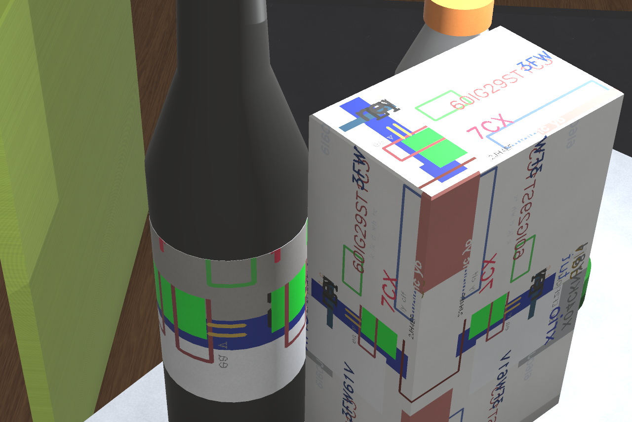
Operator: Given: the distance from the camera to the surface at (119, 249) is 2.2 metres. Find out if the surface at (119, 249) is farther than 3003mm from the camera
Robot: Nope
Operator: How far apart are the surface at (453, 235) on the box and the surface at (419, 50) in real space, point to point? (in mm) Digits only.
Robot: 131
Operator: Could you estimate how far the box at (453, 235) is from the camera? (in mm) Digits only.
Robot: 342
